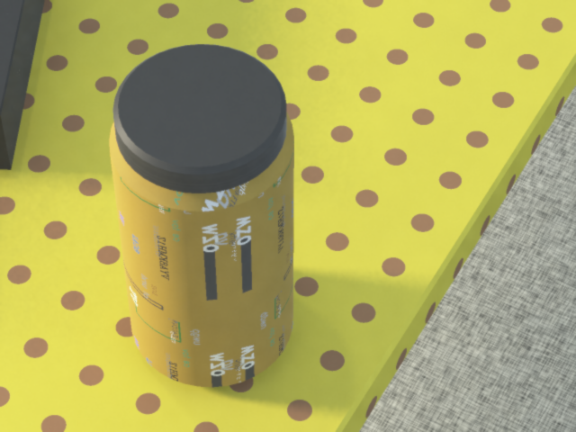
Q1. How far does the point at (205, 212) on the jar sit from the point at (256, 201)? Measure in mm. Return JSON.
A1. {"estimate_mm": 20}

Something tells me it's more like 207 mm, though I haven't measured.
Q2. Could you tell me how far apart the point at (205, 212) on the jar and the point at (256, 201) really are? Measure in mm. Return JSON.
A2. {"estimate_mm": 20}

